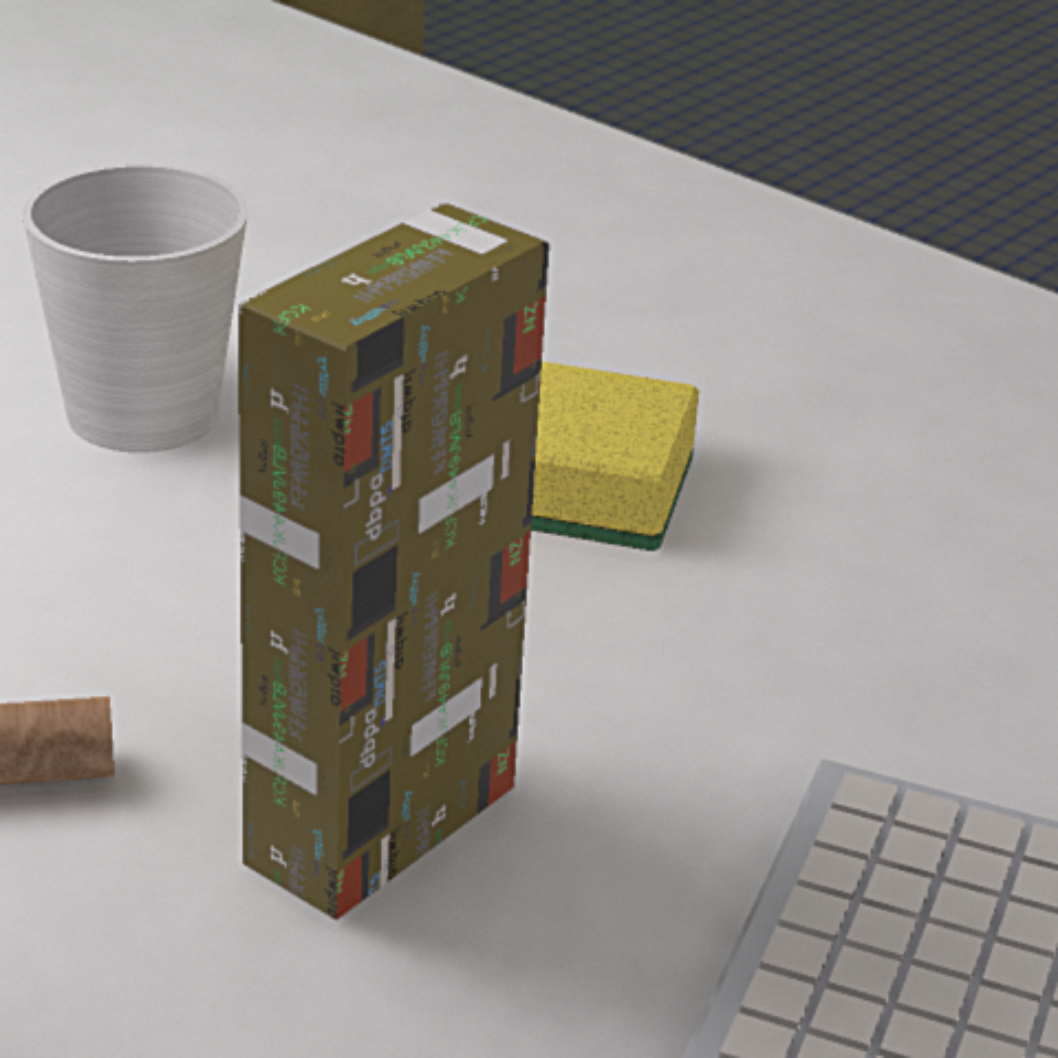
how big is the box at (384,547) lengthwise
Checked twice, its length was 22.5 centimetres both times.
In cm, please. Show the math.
Real span = 22.5 cm, as given
No estimate is needed, so the answer is 22.5 cm.
